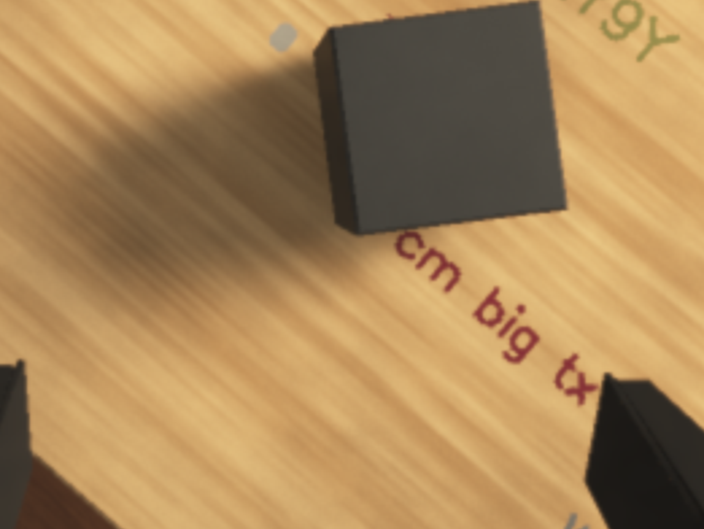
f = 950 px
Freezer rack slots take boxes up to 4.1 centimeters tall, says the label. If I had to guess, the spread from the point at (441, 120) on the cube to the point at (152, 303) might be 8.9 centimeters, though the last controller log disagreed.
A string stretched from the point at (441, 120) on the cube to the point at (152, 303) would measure 11.1 centimeters.
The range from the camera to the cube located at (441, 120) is 25 centimeters.
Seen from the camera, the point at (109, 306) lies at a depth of 29.9 centimeters.
